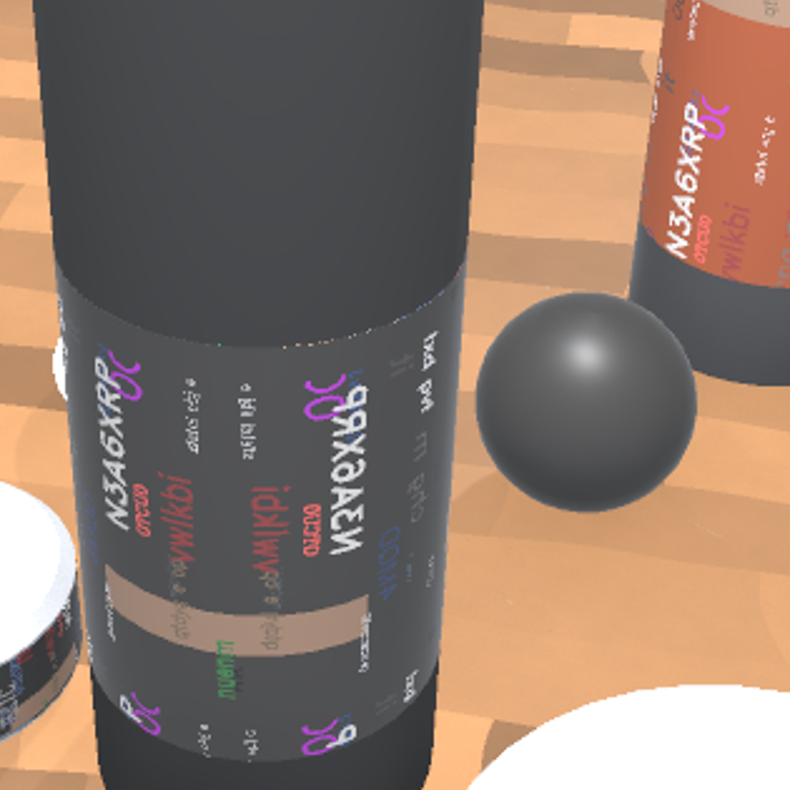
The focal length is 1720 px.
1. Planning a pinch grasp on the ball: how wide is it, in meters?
~0.064 m
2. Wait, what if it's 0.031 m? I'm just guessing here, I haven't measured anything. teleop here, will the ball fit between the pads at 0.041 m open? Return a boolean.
False
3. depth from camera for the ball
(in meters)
~0.489 m
